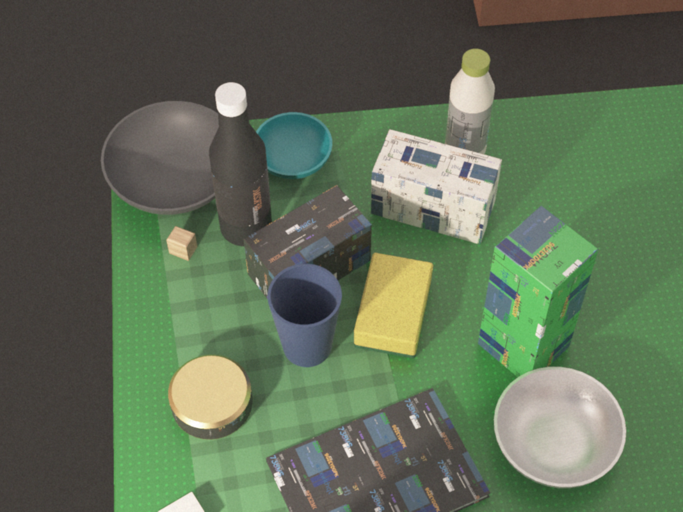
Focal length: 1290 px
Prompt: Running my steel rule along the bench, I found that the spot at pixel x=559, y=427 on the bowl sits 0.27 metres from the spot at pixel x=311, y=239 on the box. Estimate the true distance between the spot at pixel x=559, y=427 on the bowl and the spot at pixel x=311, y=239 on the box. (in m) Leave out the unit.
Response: 0.27

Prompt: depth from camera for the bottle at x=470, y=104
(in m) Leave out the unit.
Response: 1.19

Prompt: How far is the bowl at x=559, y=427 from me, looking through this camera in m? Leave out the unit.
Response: 1.1

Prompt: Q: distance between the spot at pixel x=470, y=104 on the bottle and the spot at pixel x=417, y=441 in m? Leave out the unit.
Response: 0.32

